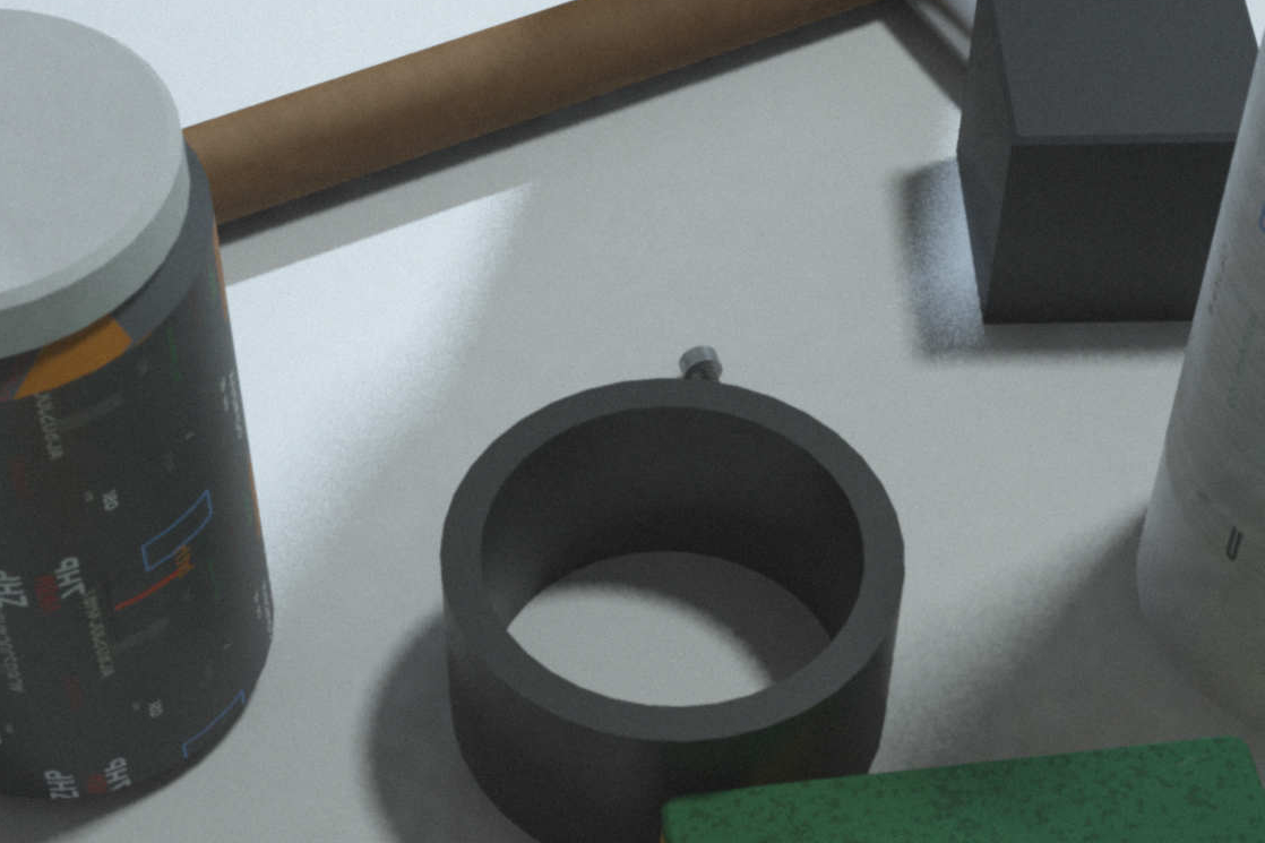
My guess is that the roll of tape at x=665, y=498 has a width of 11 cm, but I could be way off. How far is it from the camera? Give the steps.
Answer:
True span: about 8.9 cm
Endpoints: (446, 643), (899, 610)
Span in the image = sqrt((899 - 446)^2 + (643 - 610)^2) = 454 px
Focal length: about 2680 px
Distance = focal length * true span / span in the image = 2680 * 8.9 / 454 = 52.5 cm
